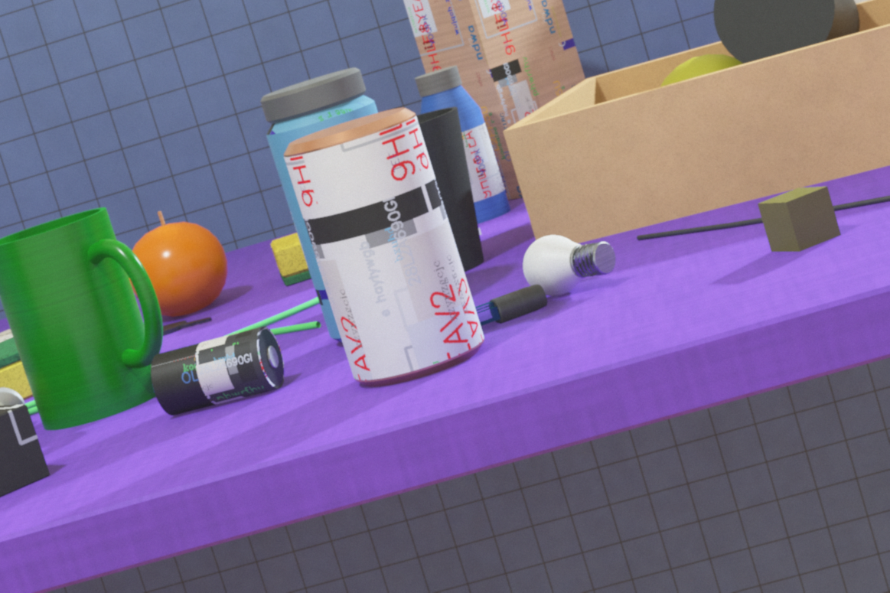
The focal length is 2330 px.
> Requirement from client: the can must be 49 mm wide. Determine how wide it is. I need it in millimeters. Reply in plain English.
It's about 65 mm across.
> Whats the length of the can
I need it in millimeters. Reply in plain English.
It comes to about 125 mm.
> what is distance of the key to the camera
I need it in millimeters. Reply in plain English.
Its depth is about 1523 mm.
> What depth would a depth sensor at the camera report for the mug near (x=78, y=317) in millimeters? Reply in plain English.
The camera is 1261 mm from the mug near (x=78, y=317).
